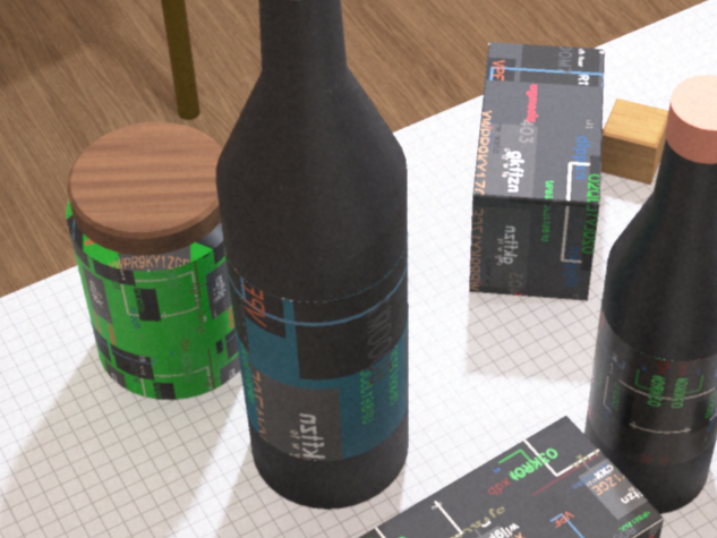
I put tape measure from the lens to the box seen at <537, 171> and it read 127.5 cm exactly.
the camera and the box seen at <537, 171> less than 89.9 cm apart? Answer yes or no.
no
